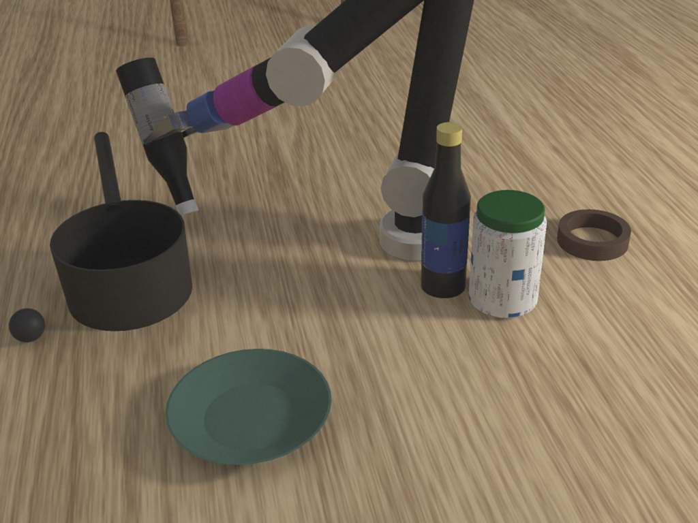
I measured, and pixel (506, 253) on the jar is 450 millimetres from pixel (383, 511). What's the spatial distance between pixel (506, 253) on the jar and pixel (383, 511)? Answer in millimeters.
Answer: 450 mm
